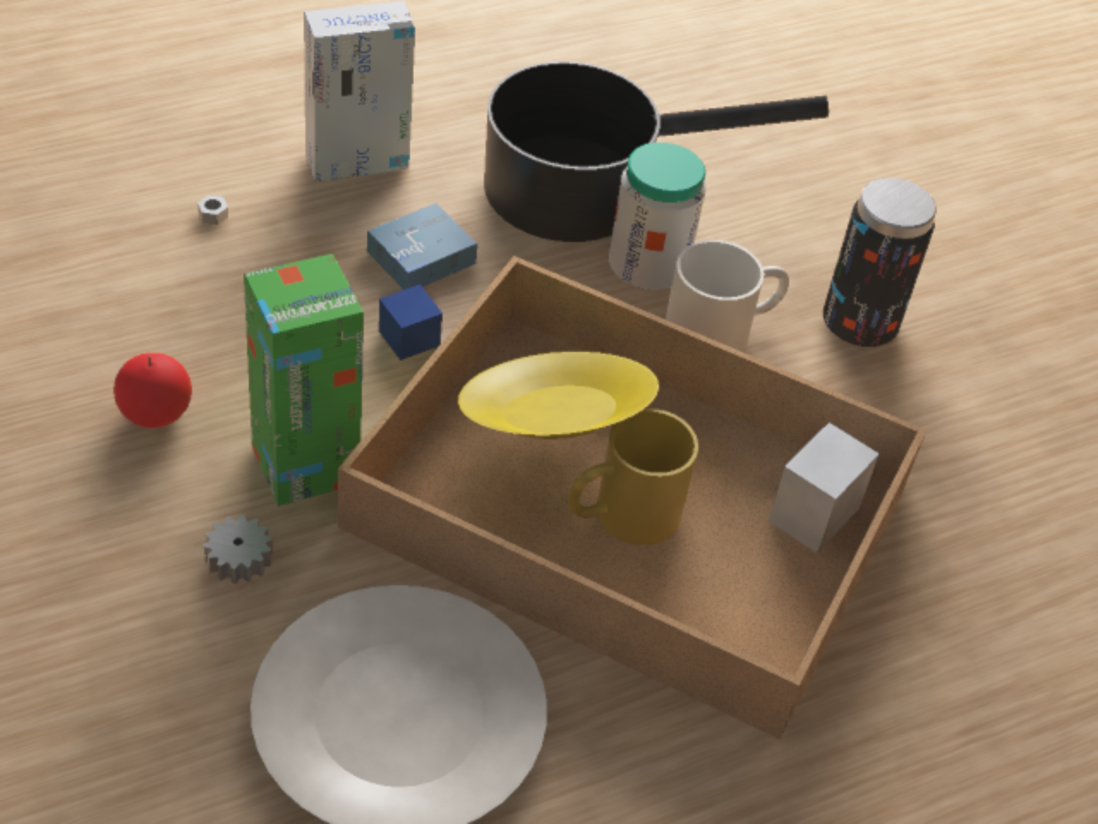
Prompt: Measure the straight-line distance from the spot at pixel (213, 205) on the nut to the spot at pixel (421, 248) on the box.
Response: Roughly 0.22 m

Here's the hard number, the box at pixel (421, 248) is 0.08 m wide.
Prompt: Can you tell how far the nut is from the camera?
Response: Roughly 1.53 m

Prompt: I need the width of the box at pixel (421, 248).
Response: 0.08 m

